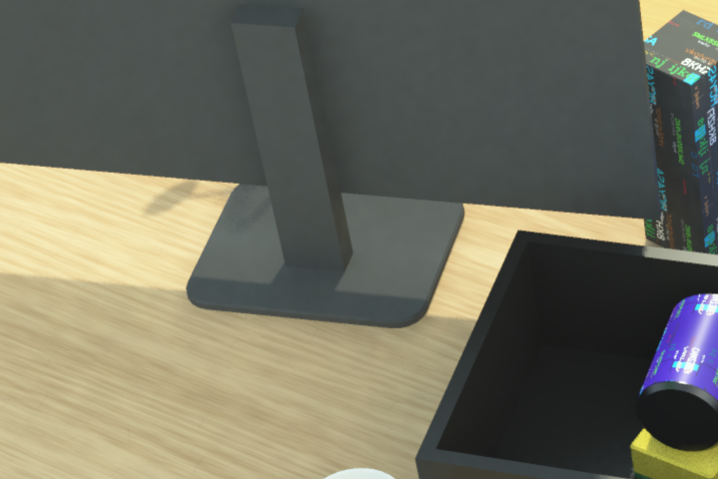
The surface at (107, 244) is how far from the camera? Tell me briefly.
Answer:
Around 2.51 m.
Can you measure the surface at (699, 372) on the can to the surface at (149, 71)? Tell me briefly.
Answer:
The distance is about 0.56 m.
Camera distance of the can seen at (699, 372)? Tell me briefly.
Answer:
Maybe 2.12 m.
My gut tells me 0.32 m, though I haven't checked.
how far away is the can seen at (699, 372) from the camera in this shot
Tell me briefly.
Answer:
The can seen at (699, 372) sits about 2.12 m away.
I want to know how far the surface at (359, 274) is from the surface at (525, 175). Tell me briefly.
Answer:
Just about 0.19 m.
